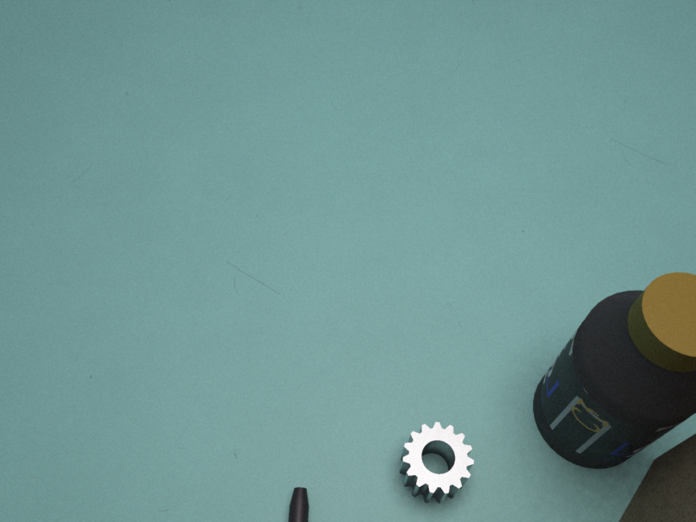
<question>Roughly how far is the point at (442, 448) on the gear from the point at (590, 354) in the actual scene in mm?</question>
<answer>81</answer>
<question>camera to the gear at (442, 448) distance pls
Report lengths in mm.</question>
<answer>294</answer>
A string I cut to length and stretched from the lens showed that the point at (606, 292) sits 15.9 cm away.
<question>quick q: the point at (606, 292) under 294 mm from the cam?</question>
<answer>yes</answer>
